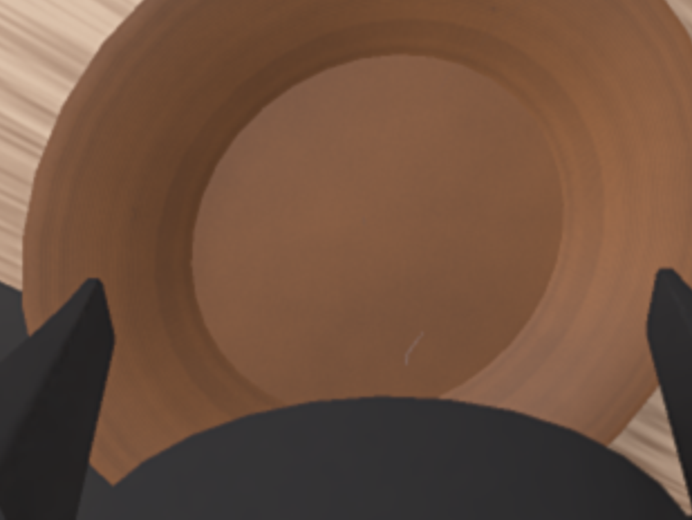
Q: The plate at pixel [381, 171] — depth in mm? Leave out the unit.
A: 214
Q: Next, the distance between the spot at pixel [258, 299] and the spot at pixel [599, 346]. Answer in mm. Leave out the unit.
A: 82
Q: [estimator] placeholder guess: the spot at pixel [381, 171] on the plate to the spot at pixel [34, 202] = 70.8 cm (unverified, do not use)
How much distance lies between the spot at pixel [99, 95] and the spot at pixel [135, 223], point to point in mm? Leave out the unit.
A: 28
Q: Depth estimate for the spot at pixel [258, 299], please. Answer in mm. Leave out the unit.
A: 218
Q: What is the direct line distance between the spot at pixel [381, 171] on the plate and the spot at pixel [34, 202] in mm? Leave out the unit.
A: 71
